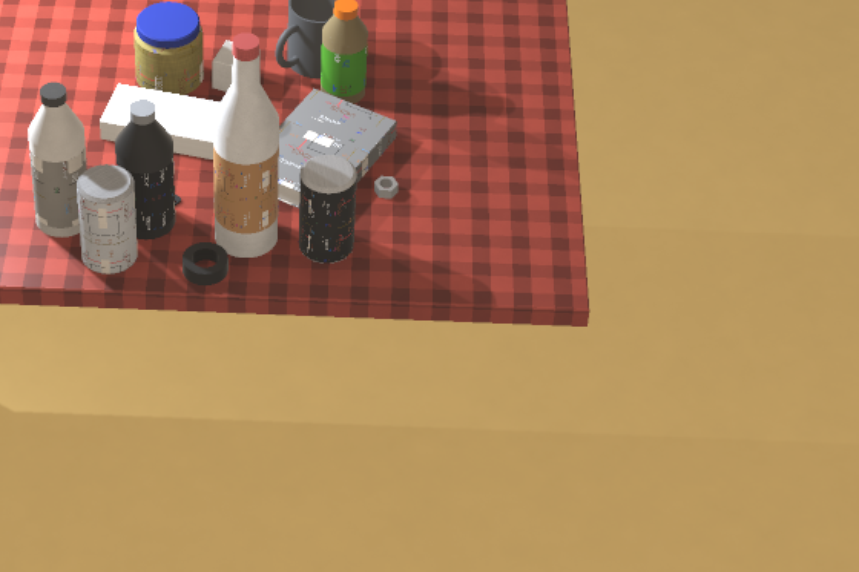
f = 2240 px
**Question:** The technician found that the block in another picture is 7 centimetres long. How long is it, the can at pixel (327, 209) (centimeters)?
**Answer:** 13 centimetres.

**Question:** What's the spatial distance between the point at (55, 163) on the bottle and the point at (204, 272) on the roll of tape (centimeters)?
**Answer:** My estimate is 21 centimetres.

